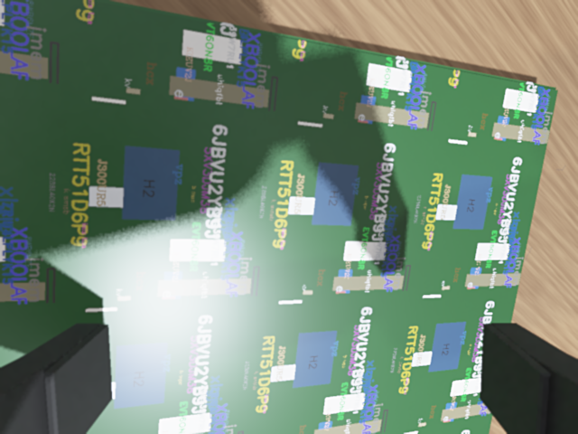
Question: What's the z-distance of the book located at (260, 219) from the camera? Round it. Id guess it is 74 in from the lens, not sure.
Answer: Its depth is about 5 in.

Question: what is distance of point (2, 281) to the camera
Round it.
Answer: It's 4 in away.

